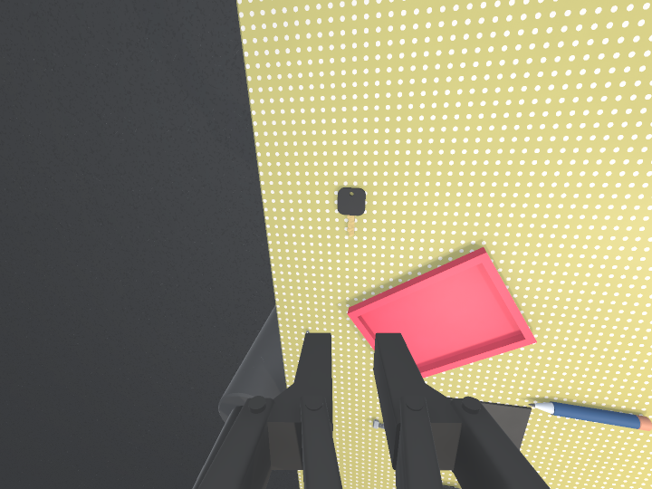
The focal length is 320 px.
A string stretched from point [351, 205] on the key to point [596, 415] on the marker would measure 13.7 inches.
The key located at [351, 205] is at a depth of 12.3 inches.
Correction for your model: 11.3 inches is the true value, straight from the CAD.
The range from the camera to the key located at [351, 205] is 11.3 inches.
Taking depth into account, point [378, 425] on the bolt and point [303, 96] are 14.7 inches apart.
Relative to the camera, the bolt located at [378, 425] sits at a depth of 15.5 inches.
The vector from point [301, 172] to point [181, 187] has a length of 42.5 inches.
